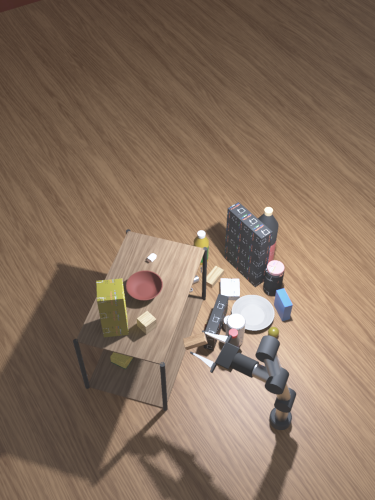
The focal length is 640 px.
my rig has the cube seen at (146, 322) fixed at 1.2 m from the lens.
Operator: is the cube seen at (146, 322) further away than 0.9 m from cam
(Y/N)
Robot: Y.
